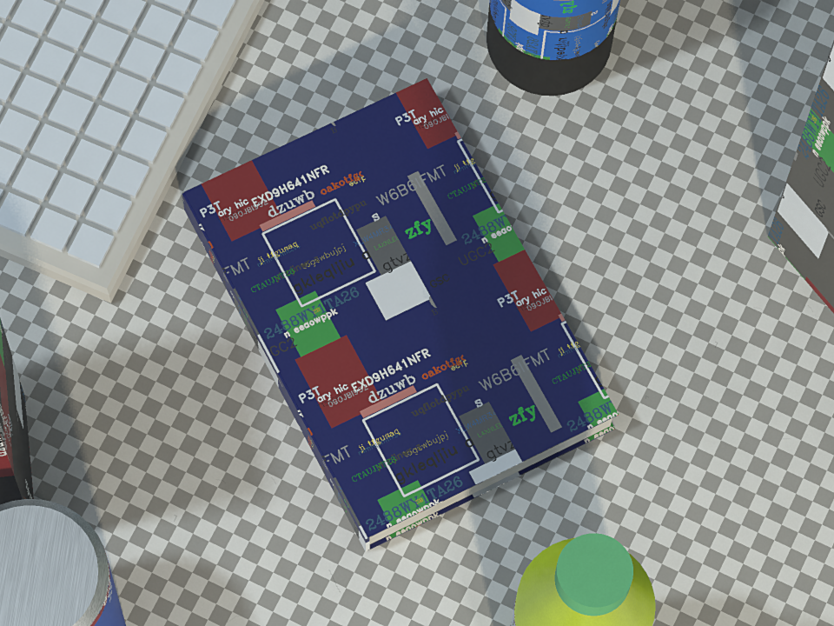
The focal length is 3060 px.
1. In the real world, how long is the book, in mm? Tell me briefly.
Estimated 187 mm.
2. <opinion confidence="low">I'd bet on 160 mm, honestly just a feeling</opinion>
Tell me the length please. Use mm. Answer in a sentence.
It's 187 mm long.
